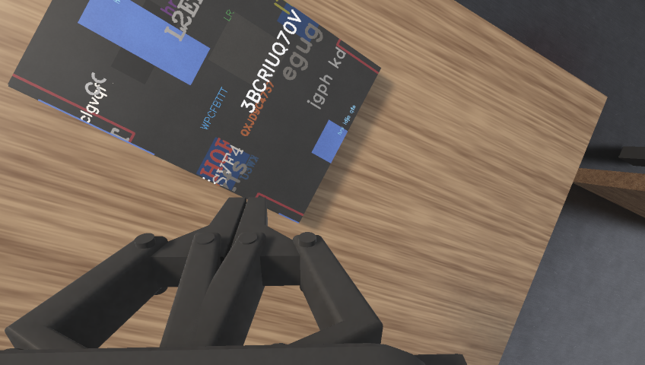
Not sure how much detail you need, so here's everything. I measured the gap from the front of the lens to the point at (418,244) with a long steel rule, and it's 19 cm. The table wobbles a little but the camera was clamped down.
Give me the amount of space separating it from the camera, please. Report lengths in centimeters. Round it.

19 cm.

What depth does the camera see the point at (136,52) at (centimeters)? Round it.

Roughly 13 cm.

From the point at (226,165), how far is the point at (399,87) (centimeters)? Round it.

Roughly 10 cm.

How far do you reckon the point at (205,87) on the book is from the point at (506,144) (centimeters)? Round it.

Roughly 17 cm.

